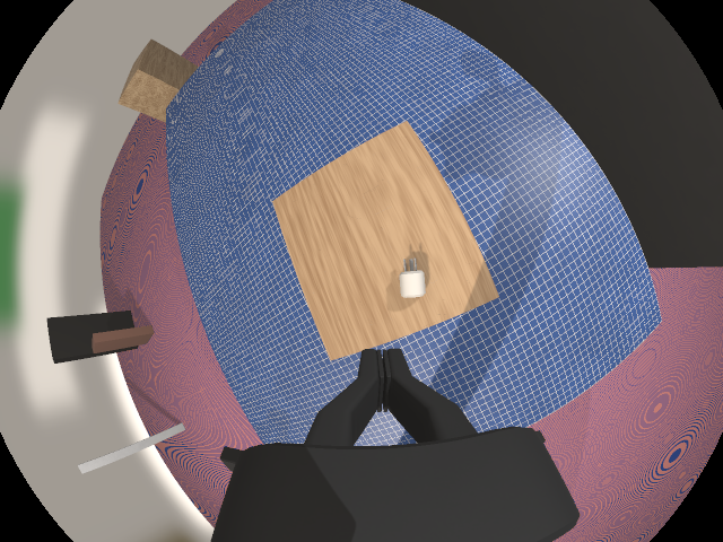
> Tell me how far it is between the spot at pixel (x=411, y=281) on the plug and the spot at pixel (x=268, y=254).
9.4 inches
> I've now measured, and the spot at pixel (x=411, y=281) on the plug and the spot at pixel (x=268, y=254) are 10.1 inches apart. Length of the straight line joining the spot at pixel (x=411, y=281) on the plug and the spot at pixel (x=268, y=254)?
10.1 inches
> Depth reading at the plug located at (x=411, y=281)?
11.5 inches
